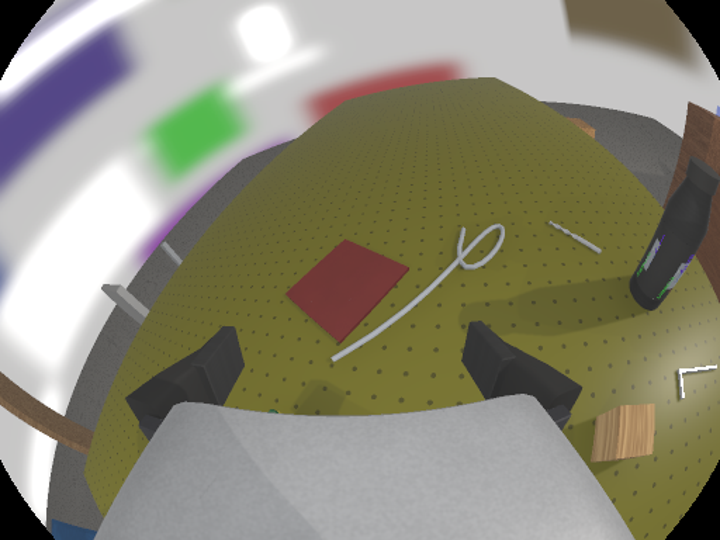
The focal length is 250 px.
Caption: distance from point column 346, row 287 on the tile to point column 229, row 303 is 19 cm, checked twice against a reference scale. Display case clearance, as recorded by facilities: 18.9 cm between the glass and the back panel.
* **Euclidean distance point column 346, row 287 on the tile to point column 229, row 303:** 19 cm.
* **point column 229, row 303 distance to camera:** 34.2 cm.
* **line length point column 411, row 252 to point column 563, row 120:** 66 cm.
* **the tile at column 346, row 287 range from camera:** 28.5 cm.
